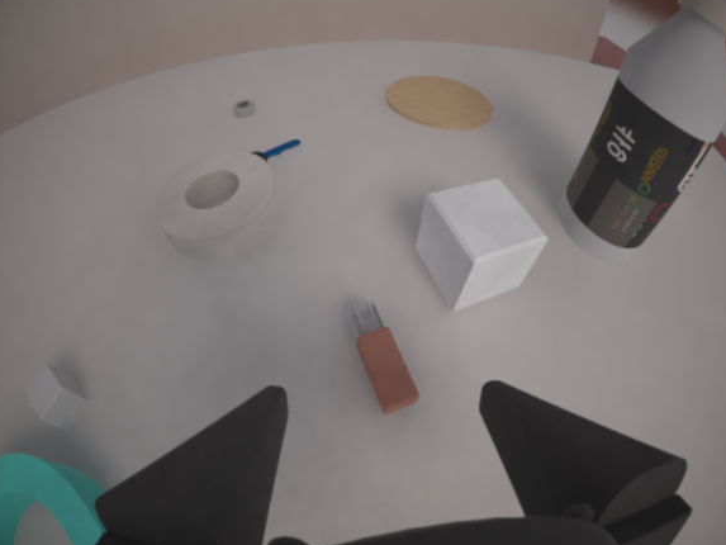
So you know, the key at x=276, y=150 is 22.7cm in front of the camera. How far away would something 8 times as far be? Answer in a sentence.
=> Going by the figure you gave, it's 181.6cm.
